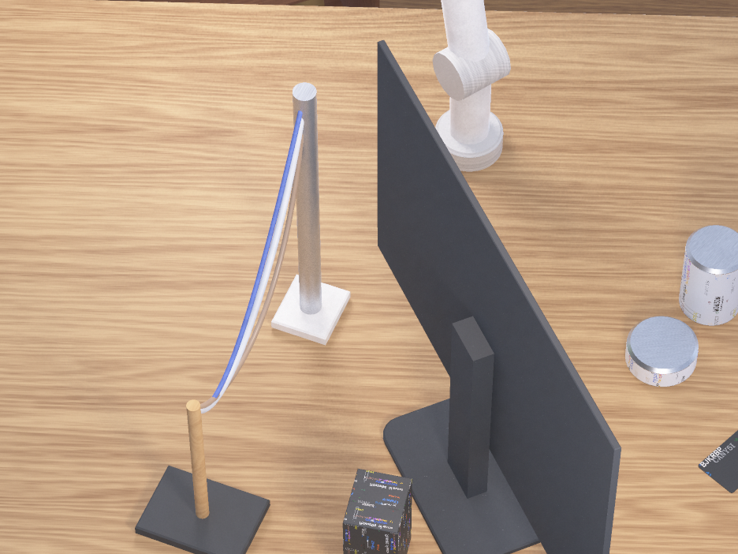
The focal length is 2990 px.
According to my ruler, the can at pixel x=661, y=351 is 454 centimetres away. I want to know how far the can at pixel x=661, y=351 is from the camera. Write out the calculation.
Depth ≈ 454.0 cm, as given
So the depth is 454.0 cm.
